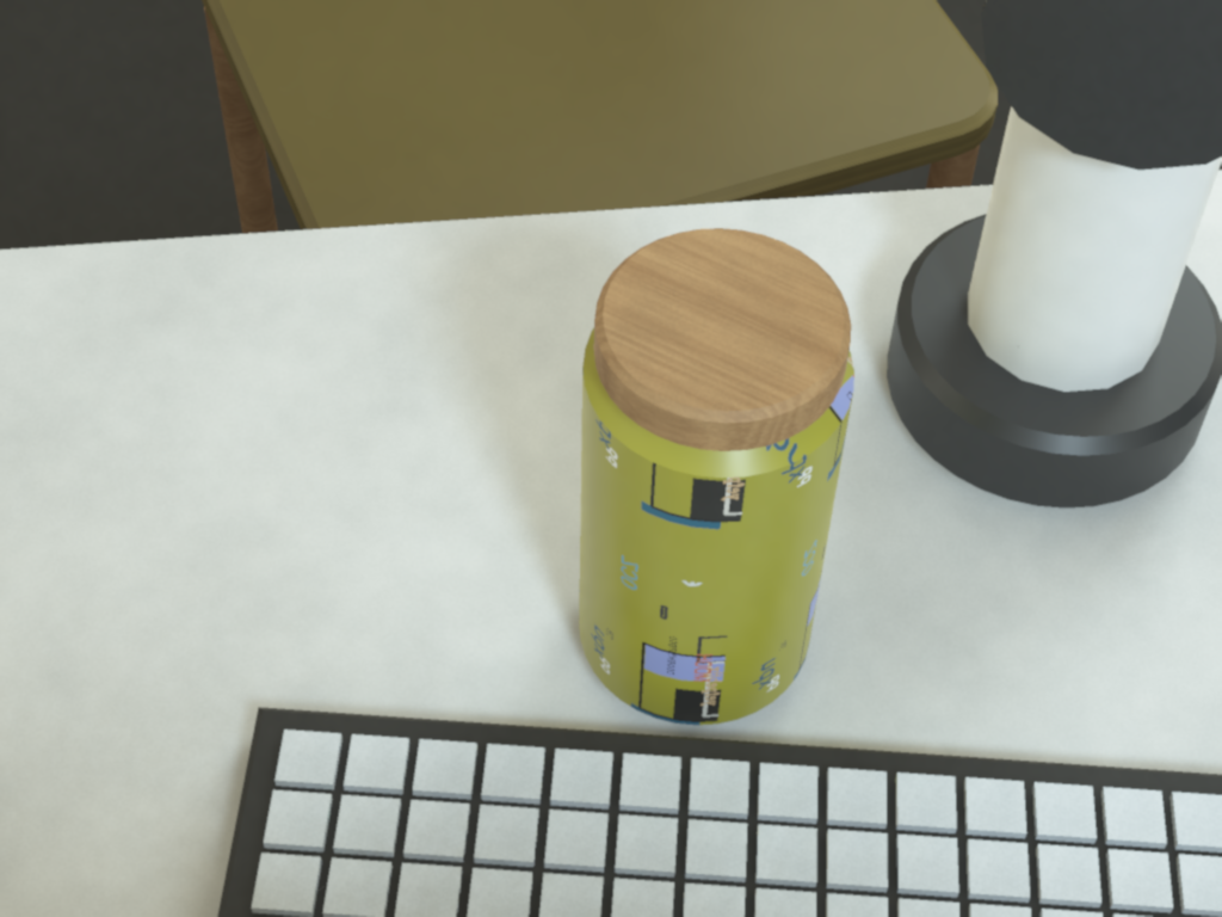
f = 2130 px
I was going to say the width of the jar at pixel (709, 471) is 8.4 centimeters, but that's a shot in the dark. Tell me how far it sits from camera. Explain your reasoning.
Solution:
Actual span ≈ 6.6 cm
Edge pixels: (582, 474), (837, 479)
Span in the image = sqrt((837 - 582)^2 + (479 - 474)^2) = 255 px
Distance = focal length * actual span / span in the image = 2130 * 6.6 / 255 = 55.1 cm
